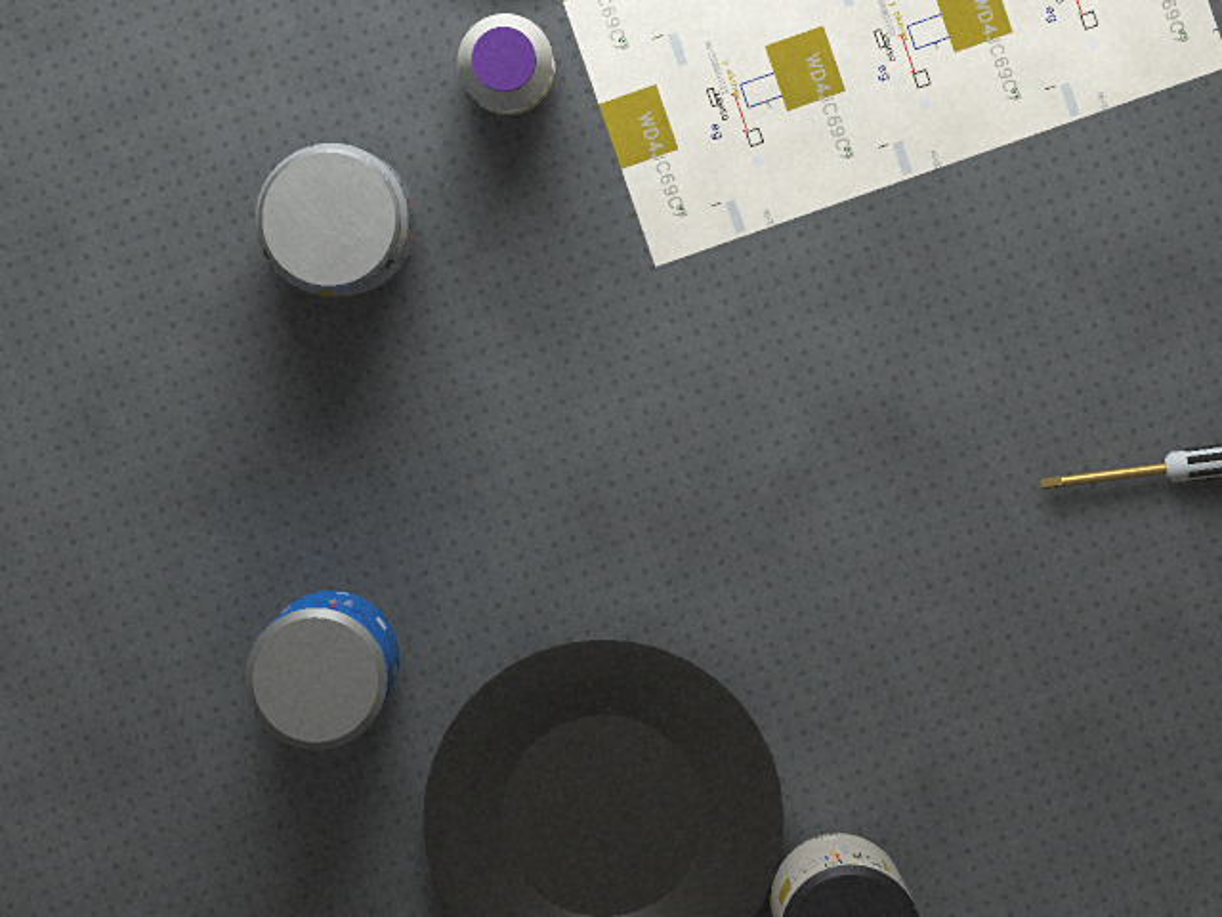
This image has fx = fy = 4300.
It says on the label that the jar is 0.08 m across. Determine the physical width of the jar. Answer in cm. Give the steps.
True span: about 8.0 cm (as stated)
Answer: 8.0 cm
